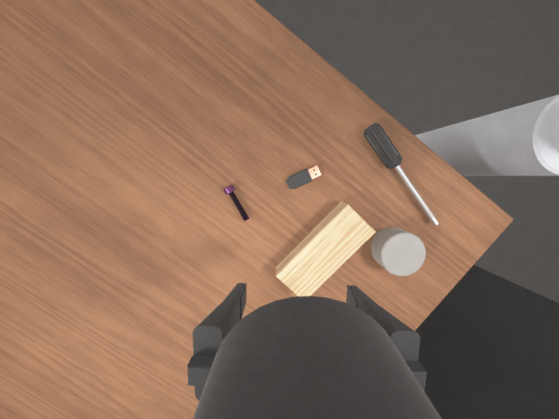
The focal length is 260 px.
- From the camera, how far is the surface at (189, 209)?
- 29.8 cm
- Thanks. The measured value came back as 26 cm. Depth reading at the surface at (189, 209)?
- 26 cm
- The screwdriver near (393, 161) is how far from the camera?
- 24.1 cm
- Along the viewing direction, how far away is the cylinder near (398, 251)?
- 24 cm
